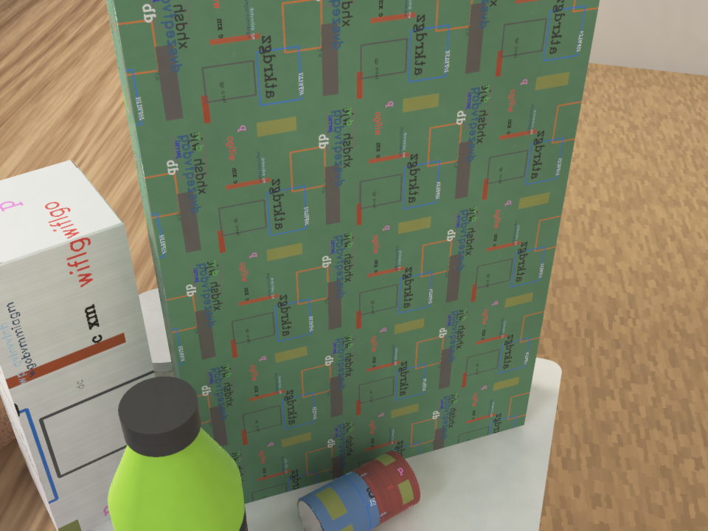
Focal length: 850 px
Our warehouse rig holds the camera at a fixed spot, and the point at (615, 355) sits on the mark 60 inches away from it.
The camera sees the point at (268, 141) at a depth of 12 inches.
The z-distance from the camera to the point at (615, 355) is 60 inches.
